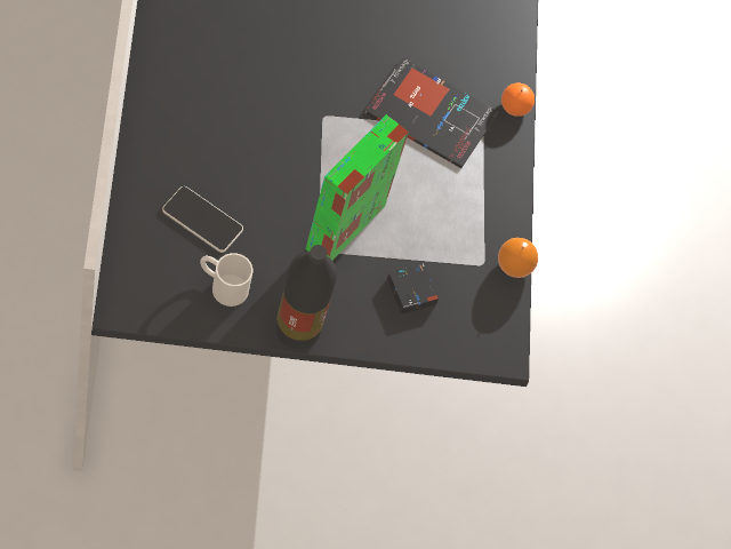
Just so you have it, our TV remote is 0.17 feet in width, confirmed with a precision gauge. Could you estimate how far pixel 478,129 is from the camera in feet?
13.4 feet
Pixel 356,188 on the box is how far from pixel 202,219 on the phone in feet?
1.2 feet
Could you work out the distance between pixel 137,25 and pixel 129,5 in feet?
1 foot
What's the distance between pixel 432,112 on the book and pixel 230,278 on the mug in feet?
1.9 feet
